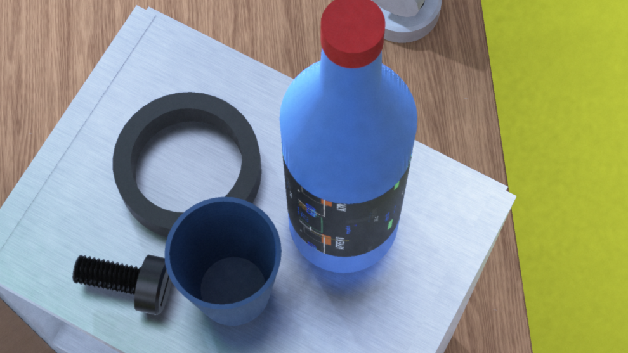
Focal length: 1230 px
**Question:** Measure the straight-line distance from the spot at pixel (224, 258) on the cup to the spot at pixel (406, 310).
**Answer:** About 128mm.

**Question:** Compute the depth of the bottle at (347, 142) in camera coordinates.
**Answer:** 641mm, roughly.

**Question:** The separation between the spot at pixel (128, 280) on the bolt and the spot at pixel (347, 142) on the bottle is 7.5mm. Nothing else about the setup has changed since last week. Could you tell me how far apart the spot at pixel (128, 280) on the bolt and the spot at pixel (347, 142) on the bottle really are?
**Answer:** 7.5mm can't be right. It looks like about 236mm.

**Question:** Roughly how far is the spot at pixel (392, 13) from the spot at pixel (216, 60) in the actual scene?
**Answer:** Around 520mm, point to point.

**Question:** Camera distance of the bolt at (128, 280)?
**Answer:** 812mm from the camera.

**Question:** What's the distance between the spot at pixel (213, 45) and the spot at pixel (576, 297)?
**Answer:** Somewhere around 1425mm.

